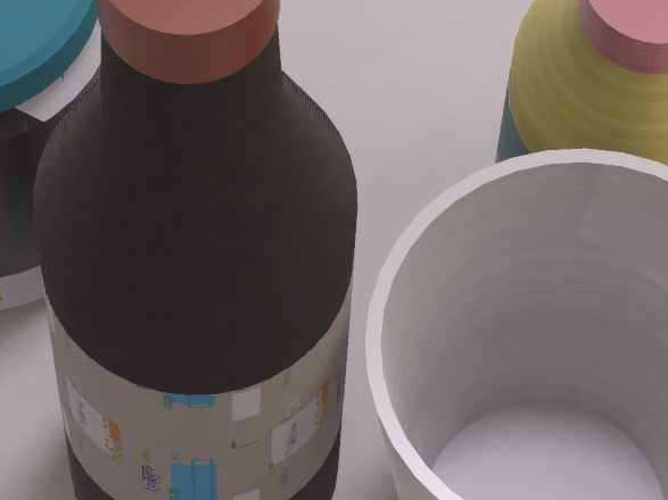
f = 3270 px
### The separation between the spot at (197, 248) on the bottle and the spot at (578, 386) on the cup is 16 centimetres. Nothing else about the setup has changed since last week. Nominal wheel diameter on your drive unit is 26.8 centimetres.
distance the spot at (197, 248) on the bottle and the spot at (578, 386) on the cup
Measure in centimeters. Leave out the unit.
16

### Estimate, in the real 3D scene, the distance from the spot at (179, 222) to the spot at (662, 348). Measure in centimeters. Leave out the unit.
14.9

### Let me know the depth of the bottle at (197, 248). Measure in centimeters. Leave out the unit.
52.9

